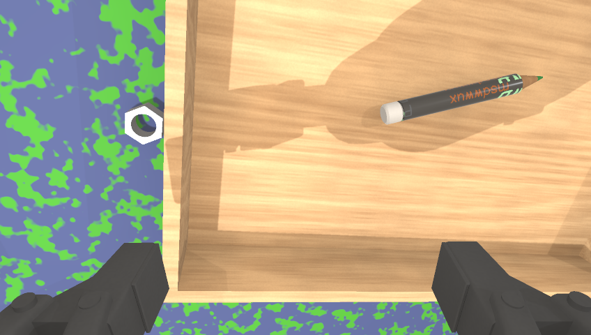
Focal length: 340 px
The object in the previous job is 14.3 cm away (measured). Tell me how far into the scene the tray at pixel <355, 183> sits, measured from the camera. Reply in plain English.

Its depth is about 19.3 cm.

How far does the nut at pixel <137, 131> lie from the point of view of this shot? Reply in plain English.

I'd say 16.1 cm.

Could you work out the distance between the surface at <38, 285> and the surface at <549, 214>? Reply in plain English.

31.4 cm or so.

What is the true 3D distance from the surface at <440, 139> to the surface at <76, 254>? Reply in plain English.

Around 21 cm.

